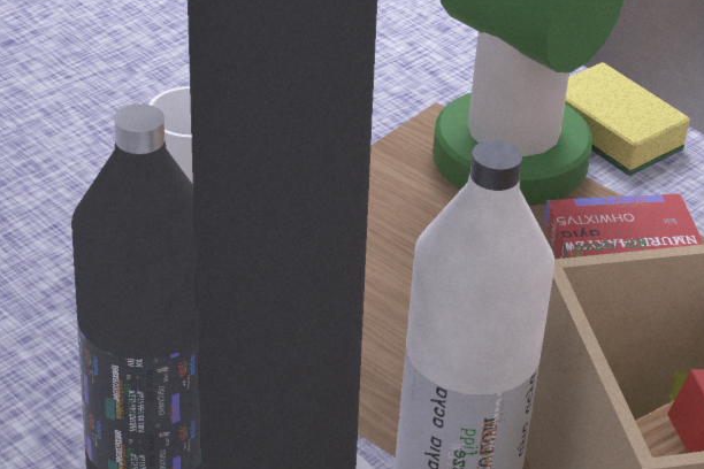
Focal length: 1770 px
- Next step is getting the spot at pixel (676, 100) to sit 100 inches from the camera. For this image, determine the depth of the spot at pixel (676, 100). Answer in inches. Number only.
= 113.8
